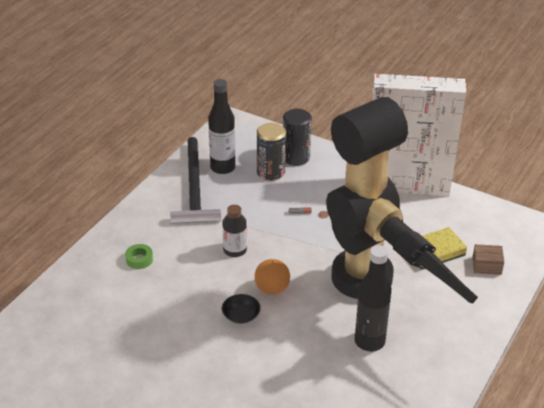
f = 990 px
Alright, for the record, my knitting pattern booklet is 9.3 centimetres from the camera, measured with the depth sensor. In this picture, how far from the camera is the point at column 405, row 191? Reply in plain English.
That's 224 centimetres.

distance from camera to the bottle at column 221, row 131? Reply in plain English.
The camera is 222 centimetres from the bottle at column 221, row 131.

